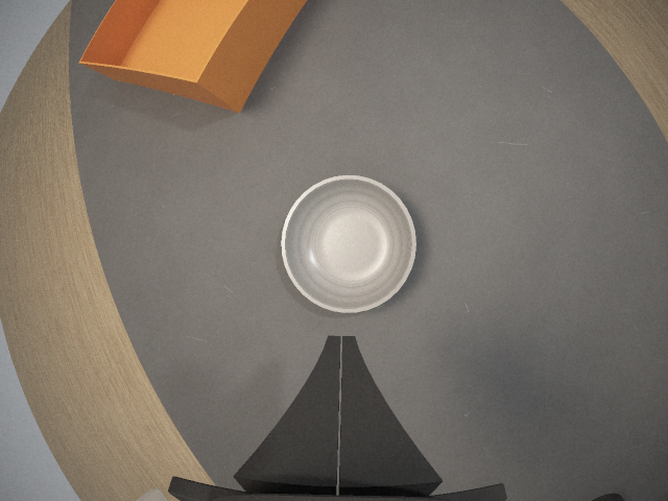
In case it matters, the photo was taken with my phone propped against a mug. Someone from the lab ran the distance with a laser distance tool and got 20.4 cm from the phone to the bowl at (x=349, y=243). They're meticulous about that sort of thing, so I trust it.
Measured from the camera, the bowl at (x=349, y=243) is 20.4 cm away.
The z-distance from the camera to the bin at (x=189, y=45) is 24.4 cm.
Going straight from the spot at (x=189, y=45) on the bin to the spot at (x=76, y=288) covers 179.1 cm.
